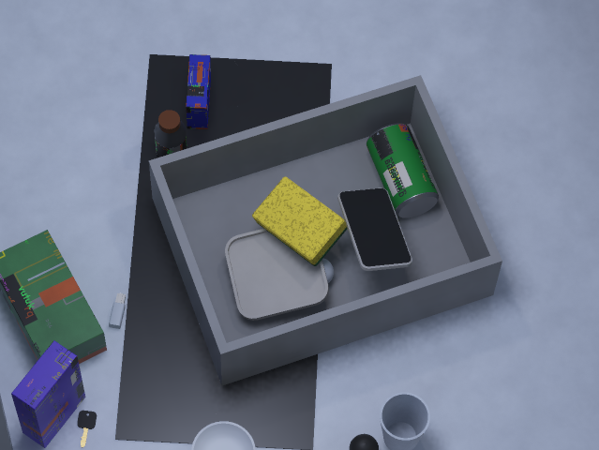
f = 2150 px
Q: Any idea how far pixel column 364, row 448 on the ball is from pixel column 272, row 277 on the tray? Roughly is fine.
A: 0.3 meters.
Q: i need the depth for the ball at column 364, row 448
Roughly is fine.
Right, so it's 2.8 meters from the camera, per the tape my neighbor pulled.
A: 2.8 meters.
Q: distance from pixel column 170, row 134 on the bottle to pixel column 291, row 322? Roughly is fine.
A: 0.3 meters.
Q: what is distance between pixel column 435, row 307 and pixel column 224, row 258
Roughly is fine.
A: 0.3 meters.
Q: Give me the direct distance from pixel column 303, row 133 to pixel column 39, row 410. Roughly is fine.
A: 0.5 meters.
